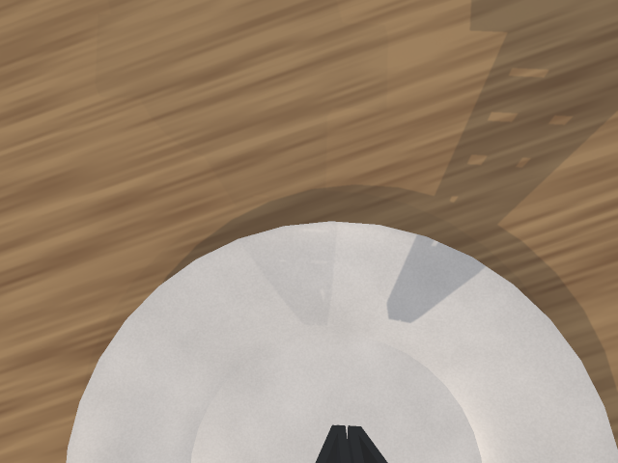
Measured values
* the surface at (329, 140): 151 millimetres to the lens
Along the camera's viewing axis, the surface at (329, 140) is 151 millimetres out.
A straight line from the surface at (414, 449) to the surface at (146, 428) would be 95 millimetres long.
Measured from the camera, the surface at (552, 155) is 147 millimetres away.
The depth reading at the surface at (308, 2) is 153 millimetres.
